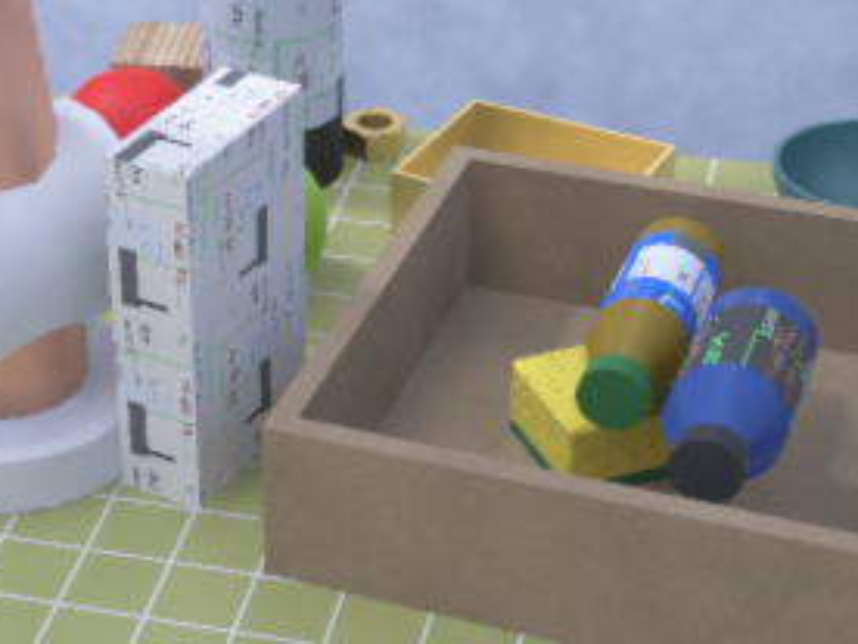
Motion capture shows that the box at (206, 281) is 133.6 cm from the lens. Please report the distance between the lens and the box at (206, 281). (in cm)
It's 133.6 cm, as stated.
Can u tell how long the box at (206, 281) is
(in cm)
It's 25.4 cm long.
